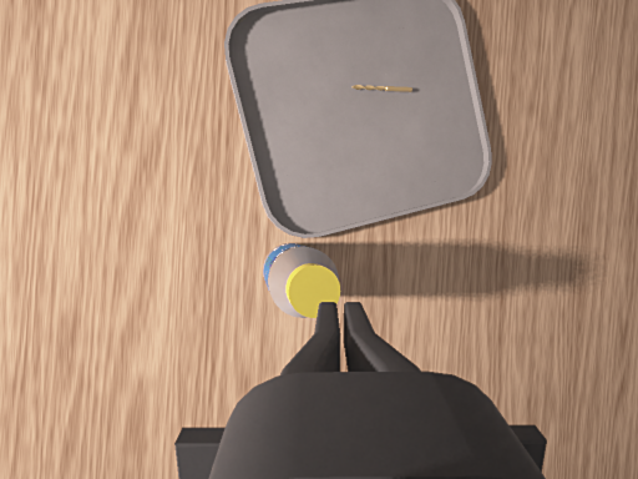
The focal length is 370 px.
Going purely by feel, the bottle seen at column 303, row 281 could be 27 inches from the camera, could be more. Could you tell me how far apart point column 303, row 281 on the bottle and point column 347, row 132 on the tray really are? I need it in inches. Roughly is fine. about 7 inches
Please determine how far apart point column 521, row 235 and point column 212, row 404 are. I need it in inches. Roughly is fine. about 13 inches
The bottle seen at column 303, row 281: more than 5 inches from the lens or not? yes
